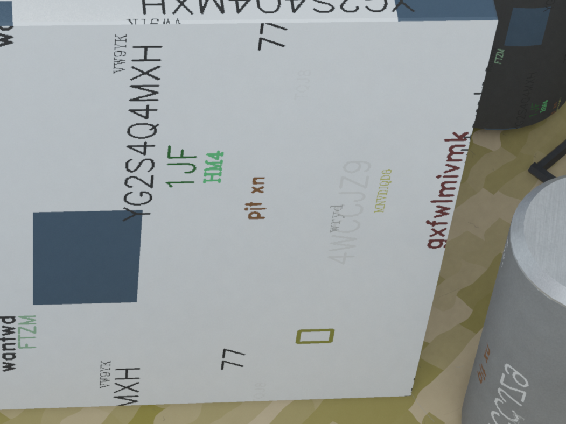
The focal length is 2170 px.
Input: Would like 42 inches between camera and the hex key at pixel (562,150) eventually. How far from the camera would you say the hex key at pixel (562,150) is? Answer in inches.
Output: About 37.3 inches.
